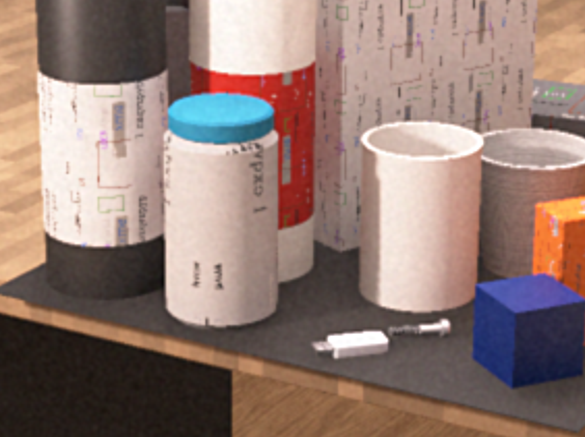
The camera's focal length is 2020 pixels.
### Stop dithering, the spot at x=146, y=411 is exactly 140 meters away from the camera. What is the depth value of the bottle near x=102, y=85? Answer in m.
1.36 meters.

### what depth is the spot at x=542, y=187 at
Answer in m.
1.41 meters.

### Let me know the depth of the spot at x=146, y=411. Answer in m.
It looks closer to 2.85 meters, so I'd double-check that 140 meters.

